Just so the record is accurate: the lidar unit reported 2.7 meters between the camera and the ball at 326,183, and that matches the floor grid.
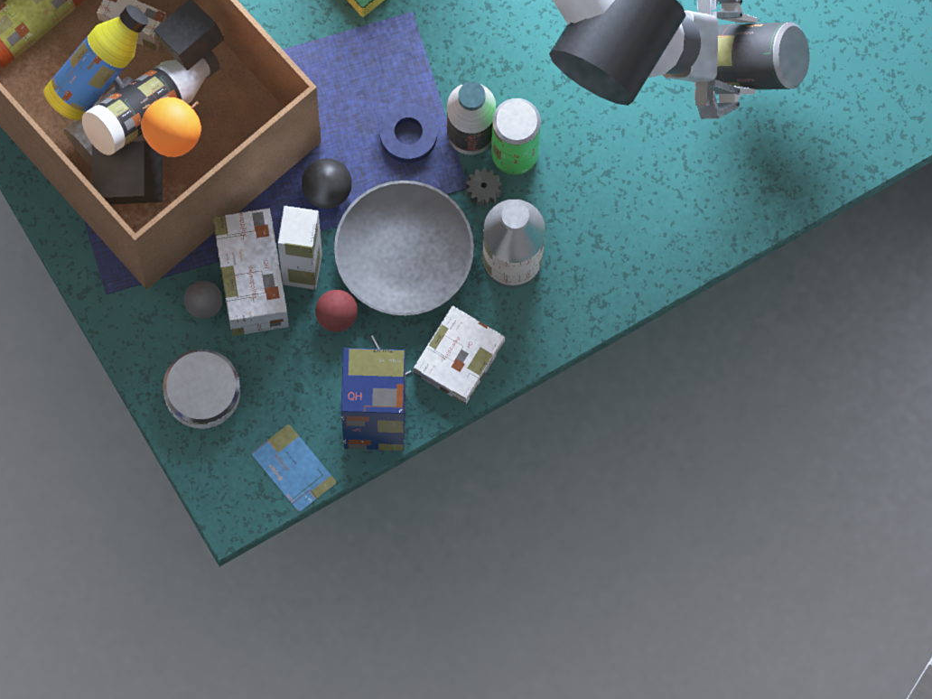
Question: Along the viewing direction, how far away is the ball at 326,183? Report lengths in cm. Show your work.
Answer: Depth ≈ 270.0 cm (as stated)
So the depth is 270.0 cm.
